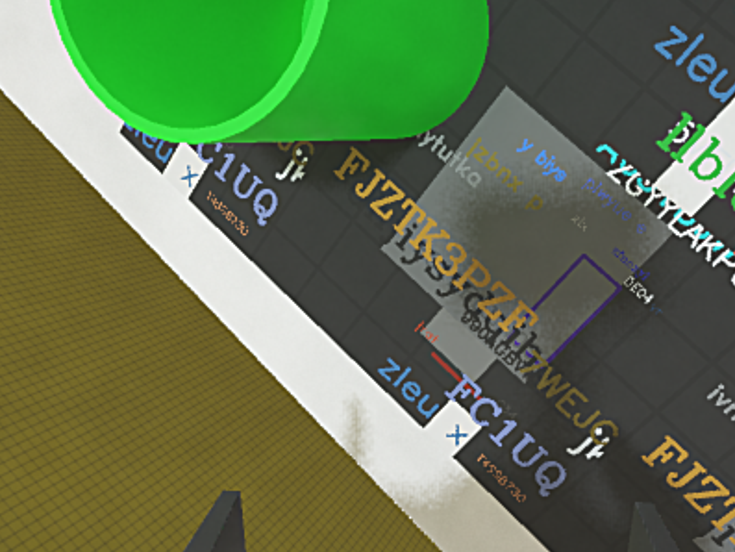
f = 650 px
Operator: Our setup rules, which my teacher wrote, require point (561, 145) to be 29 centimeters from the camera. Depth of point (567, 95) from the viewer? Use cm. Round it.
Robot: roughly 21 centimeters
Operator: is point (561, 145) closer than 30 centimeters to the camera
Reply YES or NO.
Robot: YES
